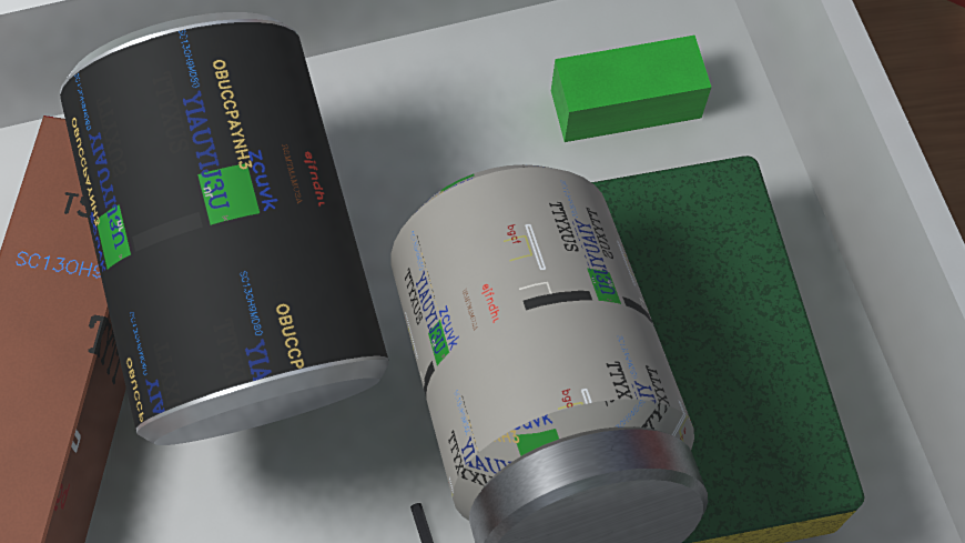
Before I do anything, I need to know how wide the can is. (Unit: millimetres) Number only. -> 71
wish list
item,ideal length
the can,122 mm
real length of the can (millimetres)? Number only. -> 120
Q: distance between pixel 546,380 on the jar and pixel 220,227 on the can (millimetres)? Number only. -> 97
